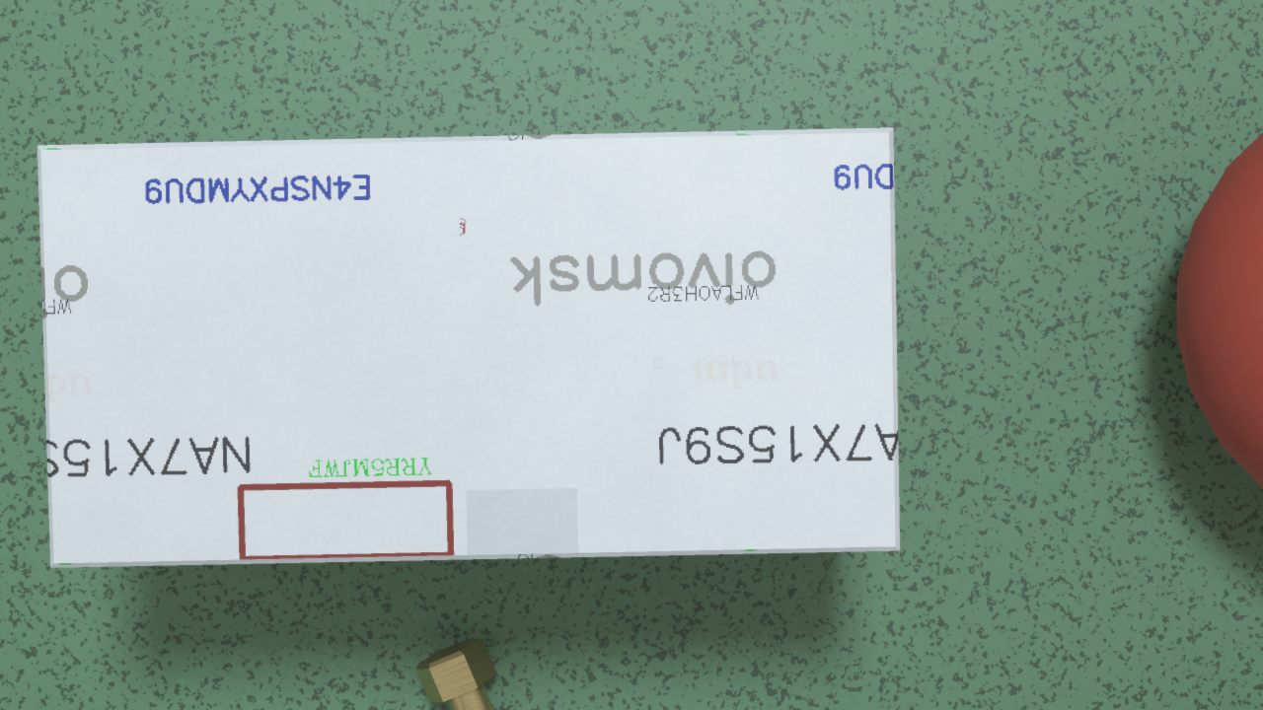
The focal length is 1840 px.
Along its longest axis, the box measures 13 centimeters.
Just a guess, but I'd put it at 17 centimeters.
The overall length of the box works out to 13 centimeters.
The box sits 29 centimeters from the camera.
